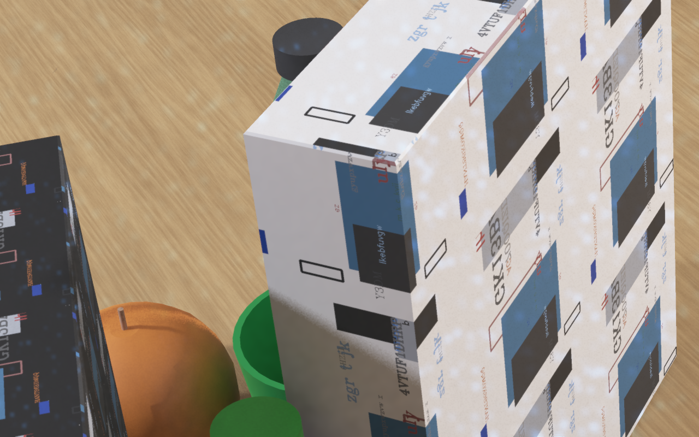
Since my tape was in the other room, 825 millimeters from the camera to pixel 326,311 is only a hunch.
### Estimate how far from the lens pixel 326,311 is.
Approximately 656 millimeters

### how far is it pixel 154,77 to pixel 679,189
Approximately 313 millimeters

